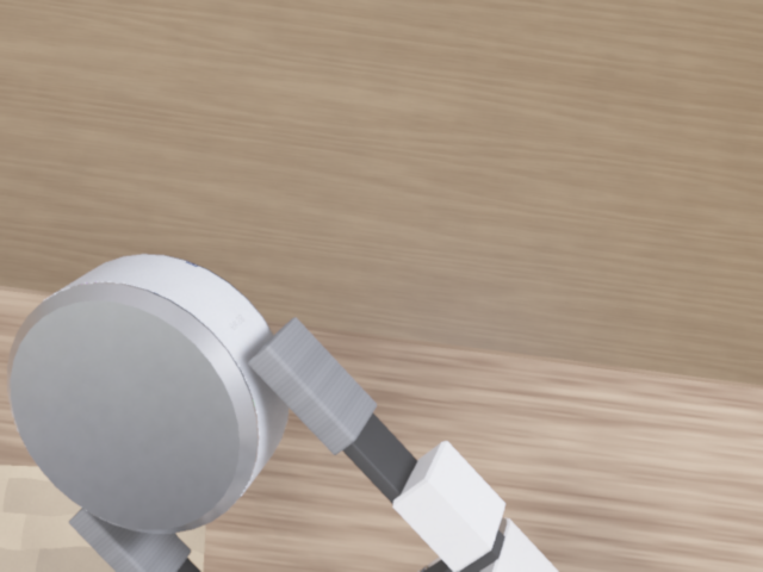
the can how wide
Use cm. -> That'd be about 8.2 centimetres.
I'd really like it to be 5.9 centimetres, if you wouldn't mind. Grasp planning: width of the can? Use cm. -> Maybe 8.2 centimetres.
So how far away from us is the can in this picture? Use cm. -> That's 30.7 centimetres.
